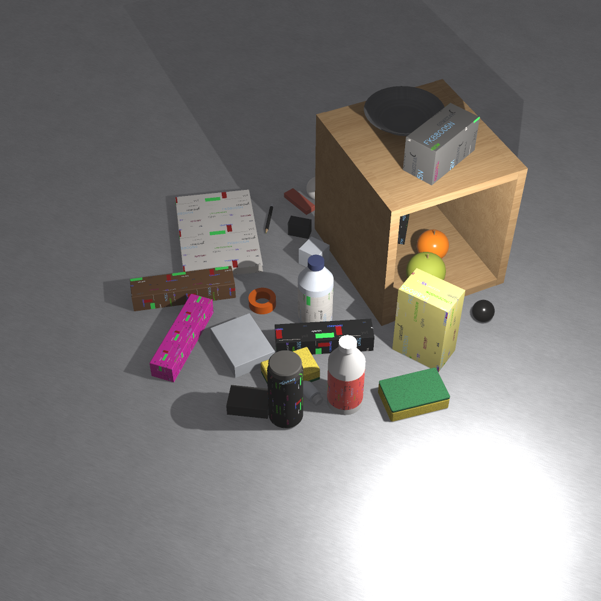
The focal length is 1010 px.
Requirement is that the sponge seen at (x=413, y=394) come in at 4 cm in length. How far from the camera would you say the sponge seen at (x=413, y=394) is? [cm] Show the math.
True size ≈ 11.4 cm
Endpoints: (382, 402), (444, 386)
Size in the image = √((444 - 382)² + (402 - 386)²) = 64 px
Depth = focal length × true size / size in the image = 1010 × 11.4 / 64 = 179.9 cm
